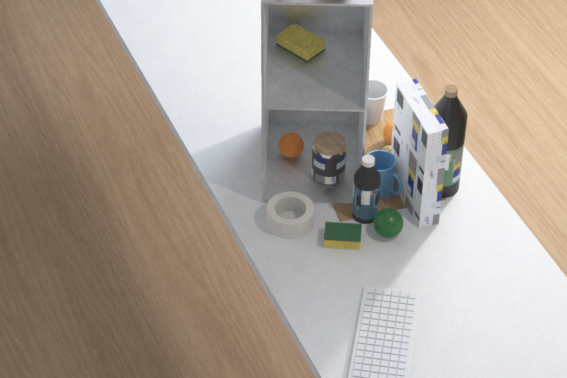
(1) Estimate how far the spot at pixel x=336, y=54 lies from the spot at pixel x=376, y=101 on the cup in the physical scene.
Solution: 0.8 feet
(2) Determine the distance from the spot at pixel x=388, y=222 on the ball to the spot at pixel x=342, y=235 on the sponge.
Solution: 0.4 feet
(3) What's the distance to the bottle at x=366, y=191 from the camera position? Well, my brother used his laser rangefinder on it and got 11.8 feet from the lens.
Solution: 11.8 feet
